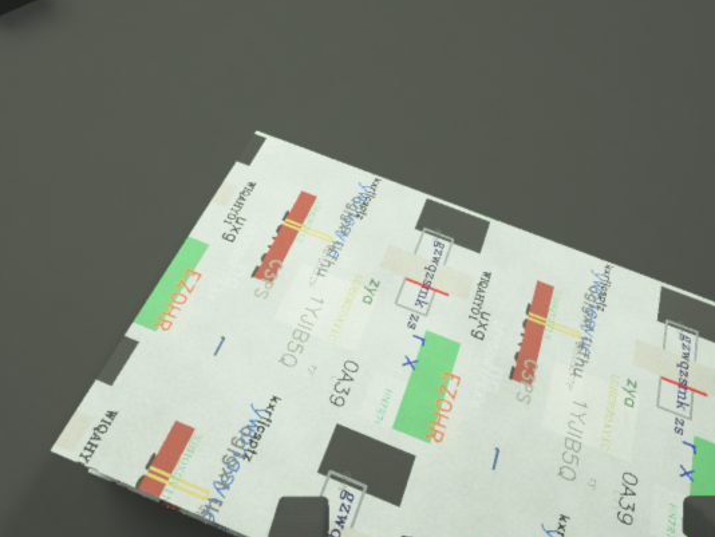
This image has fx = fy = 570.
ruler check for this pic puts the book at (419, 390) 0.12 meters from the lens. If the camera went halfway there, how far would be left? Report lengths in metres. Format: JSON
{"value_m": 0.06}
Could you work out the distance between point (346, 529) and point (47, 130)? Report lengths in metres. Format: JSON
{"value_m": 0.14}
